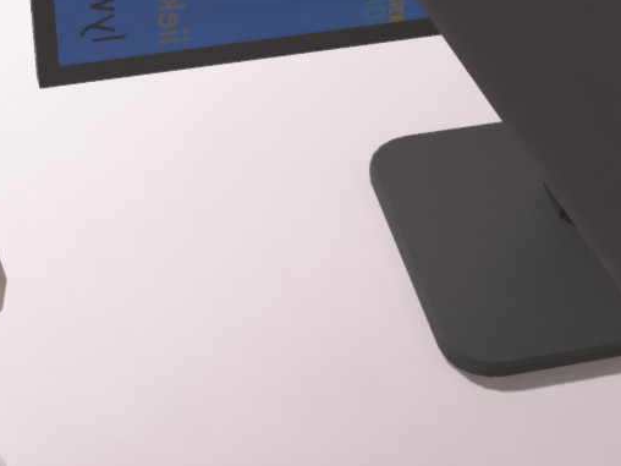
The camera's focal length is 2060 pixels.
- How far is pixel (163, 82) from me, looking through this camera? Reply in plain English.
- That's 1.113 metres.
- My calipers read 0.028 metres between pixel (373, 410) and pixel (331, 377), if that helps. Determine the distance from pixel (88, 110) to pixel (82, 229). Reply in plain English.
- I get 0.093 metres.
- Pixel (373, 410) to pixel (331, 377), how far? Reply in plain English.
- According to the information above, 0.028 metres.
